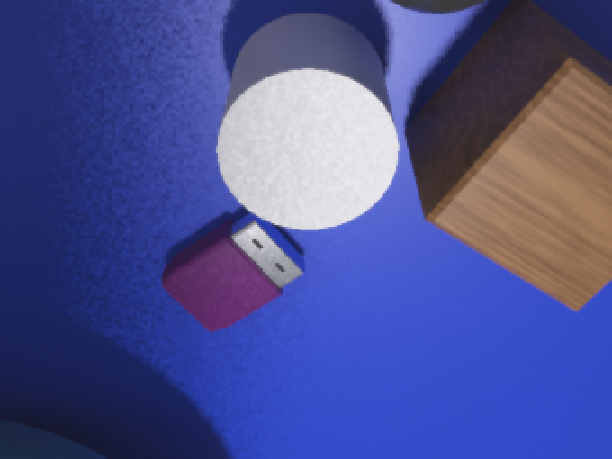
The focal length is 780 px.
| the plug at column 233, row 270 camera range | 243 millimetres |
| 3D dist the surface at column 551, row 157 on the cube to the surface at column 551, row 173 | 4 millimetres |
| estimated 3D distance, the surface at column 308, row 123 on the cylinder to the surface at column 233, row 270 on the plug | 74 millimetres |
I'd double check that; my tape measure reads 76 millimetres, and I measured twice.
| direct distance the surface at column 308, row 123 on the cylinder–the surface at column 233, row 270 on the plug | 76 millimetres |
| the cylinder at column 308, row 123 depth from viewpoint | 189 millimetres |
